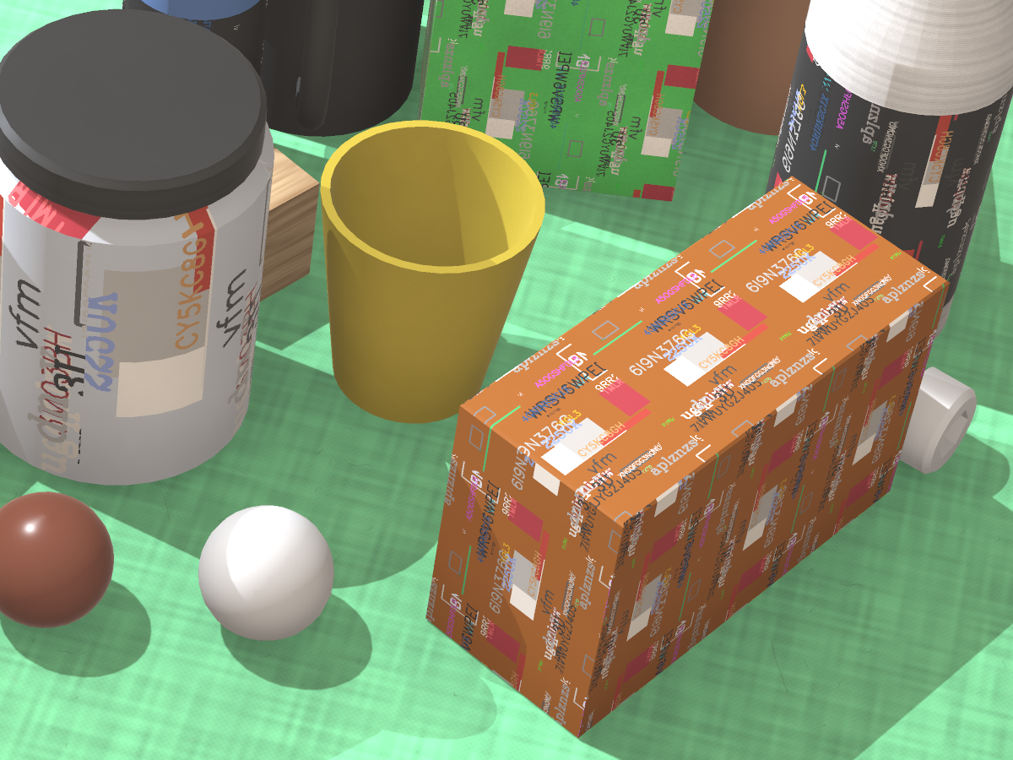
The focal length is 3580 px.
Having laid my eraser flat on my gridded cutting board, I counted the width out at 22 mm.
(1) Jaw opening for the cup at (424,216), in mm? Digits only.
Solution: 62
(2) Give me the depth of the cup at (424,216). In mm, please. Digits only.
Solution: 1137
